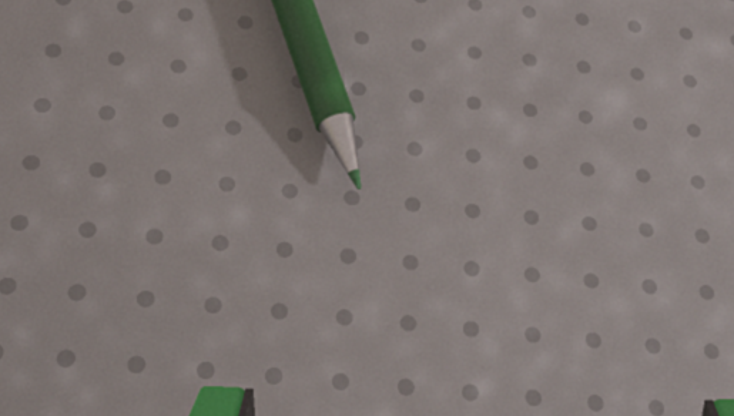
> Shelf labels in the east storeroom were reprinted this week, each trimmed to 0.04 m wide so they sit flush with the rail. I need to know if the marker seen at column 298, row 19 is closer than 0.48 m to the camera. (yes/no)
yes
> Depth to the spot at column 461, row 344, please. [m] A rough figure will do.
0.37 m
